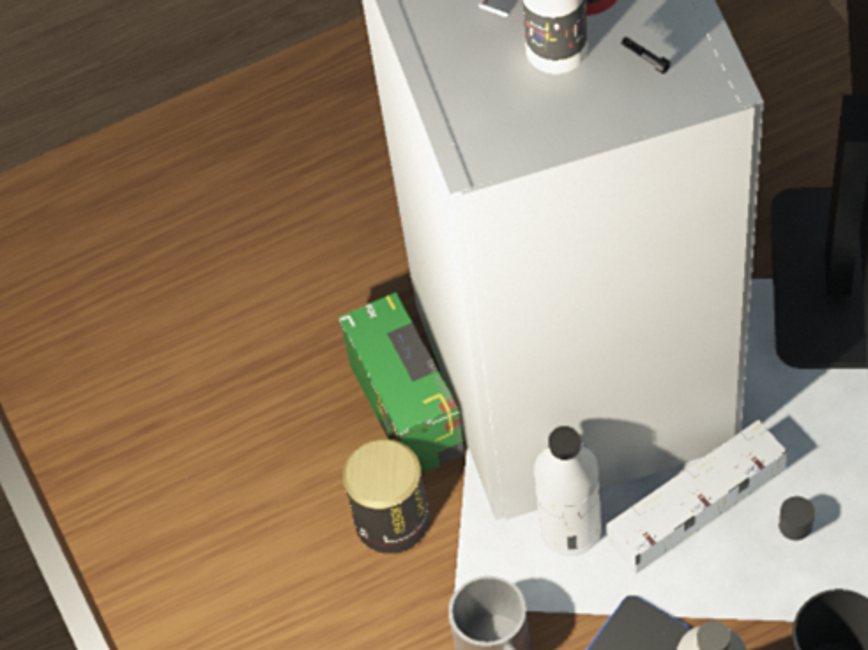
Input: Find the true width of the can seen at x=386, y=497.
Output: 0.2 ft or so.
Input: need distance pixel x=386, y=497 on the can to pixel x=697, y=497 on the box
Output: Looks like 1 ft.
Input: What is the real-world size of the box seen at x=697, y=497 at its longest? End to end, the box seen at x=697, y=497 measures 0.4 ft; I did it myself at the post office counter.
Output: You said it's 0.4 ft.
